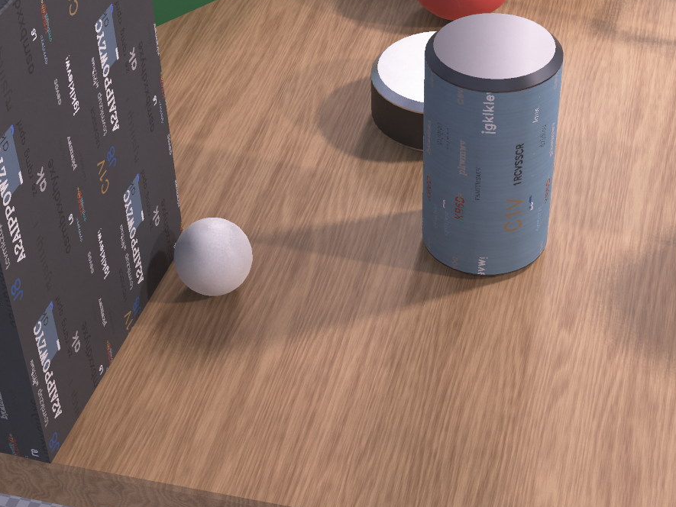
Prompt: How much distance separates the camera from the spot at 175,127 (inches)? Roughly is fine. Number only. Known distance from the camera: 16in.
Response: 16

